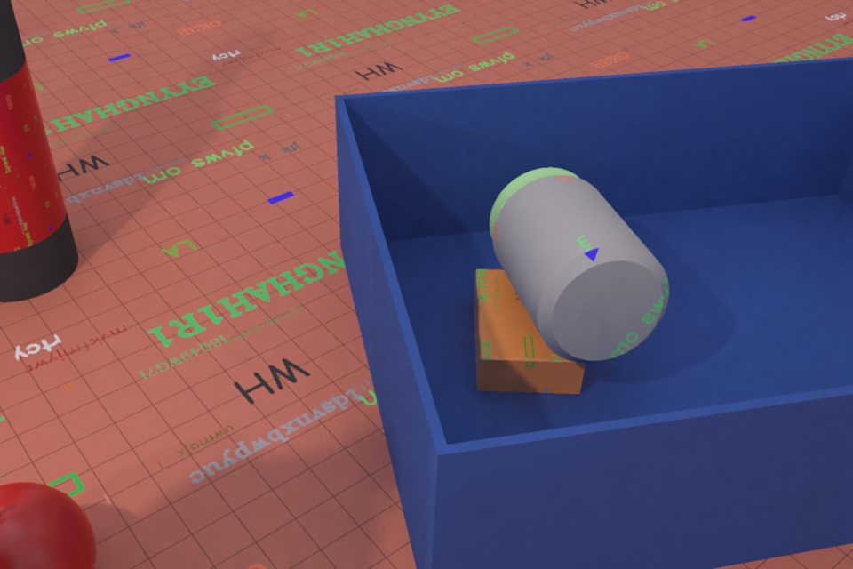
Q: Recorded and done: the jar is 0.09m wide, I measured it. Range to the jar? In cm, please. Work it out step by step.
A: True size: about 9.0 cm (your figure)
Edge pixels: (524, 307), (624, 221)
Size in the image = sqrt((624 - 524)^2 + (307 - 221)^2) = 132 px
Focal length: about 920 px
Depth = focal length * true size / size in the image = 920 * 9.0 / 132 = 62.7 cm
